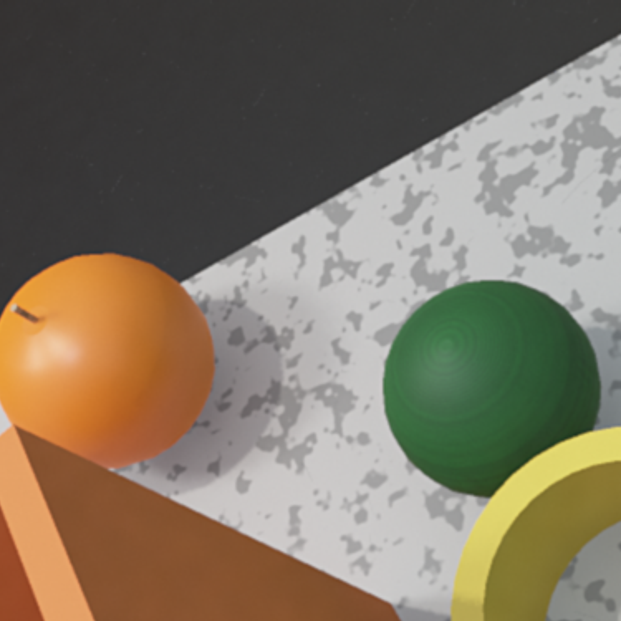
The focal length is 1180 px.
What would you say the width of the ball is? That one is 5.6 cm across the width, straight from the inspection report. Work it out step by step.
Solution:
Actual size ~ 5.6 cm (given)
So the width is 5.6 cm.
